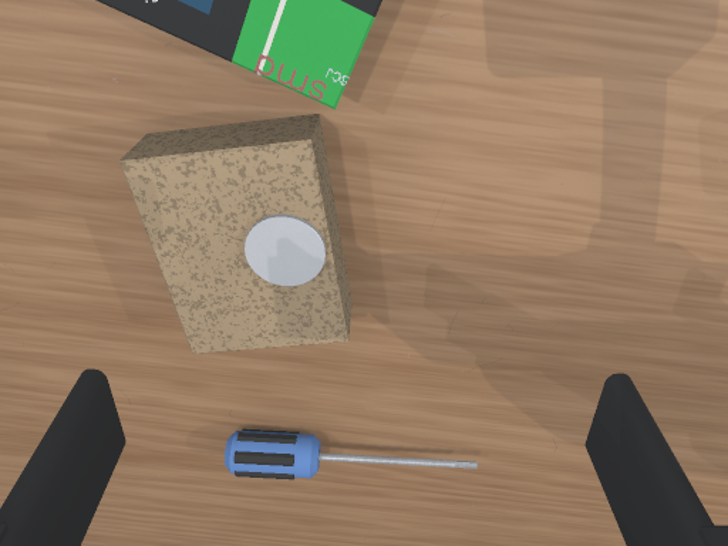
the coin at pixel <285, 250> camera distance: 17.9cm
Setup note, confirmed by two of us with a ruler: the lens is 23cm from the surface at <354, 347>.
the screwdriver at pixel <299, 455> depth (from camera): 24.3cm
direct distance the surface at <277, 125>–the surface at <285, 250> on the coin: 3.7cm
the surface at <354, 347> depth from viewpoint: 23cm
